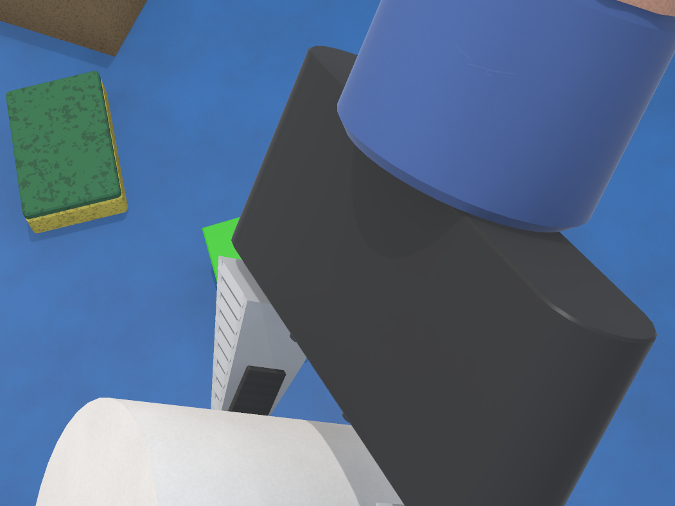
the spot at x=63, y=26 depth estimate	887 mm.
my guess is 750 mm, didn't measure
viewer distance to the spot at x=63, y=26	887 mm.
